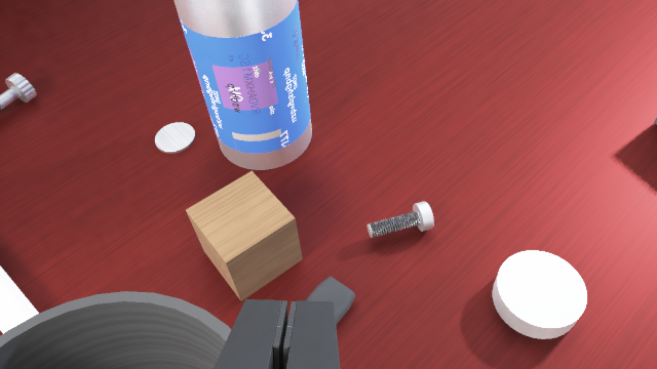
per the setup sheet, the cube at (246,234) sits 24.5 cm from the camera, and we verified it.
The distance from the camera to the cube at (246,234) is 24.5 cm.
